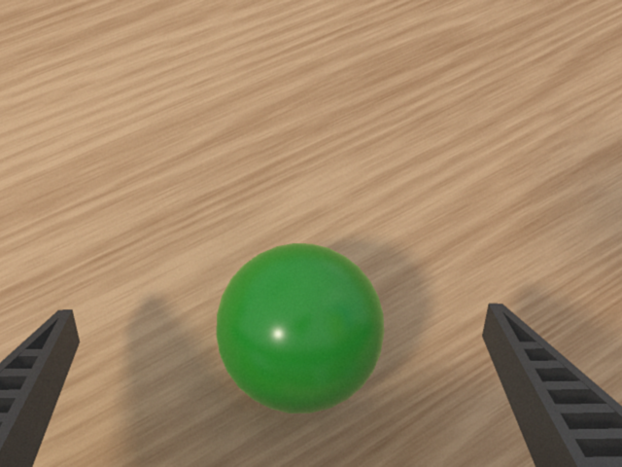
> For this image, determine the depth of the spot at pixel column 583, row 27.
~9.1 inches
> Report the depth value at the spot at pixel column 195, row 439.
~6.4 inches
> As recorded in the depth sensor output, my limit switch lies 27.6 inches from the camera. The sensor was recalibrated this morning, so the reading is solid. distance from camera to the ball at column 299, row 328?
~5.3 inches
